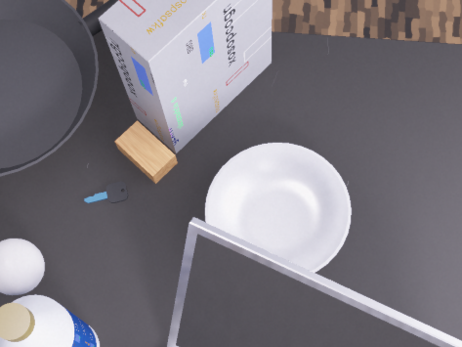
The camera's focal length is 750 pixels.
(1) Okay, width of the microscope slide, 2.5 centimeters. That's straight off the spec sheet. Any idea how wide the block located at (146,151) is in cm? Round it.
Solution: 4 centimeters.
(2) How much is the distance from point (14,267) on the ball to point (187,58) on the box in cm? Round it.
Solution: 27 centimeters.
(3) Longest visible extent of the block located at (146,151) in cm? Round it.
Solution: 6 centimeters.
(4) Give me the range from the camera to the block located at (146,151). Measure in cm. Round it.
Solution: 80 centimeters.
